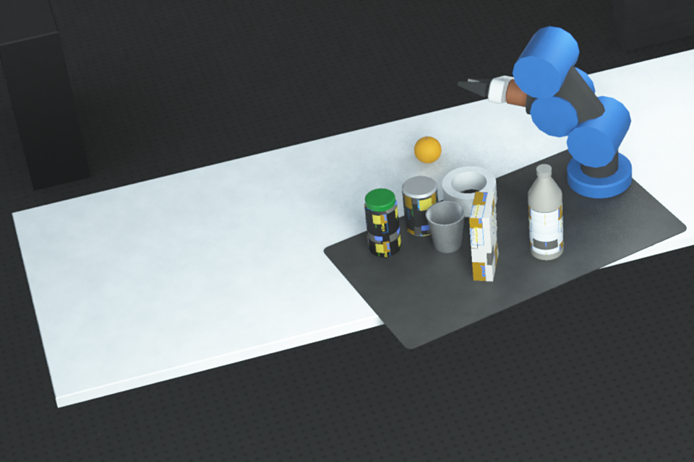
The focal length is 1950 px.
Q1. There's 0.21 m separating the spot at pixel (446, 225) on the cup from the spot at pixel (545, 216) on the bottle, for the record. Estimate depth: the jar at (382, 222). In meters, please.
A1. 4.06 m.

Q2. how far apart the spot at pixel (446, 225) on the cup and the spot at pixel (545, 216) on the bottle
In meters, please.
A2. 0.21 m.

